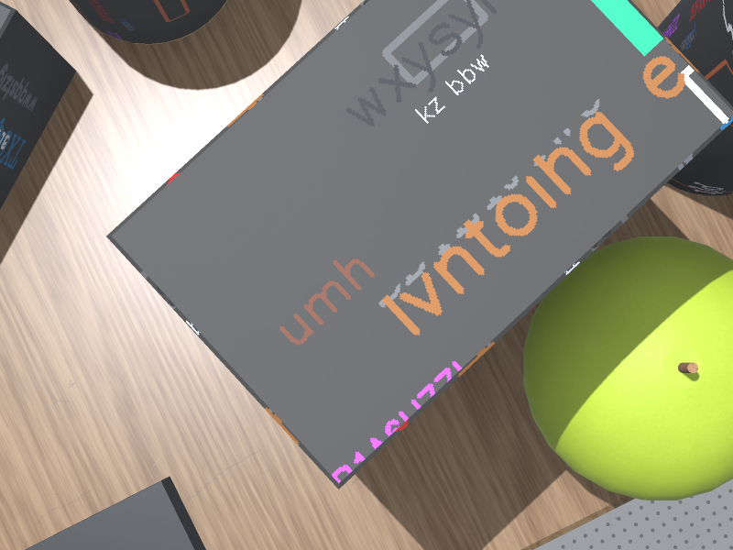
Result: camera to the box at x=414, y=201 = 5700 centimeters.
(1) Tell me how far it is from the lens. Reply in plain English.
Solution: It looks closer to 24.2 centimeters, so I'd double-check that 5700 centimeters.
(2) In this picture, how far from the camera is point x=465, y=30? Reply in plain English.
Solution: It's roughly 24.4 centimeters from the lens.
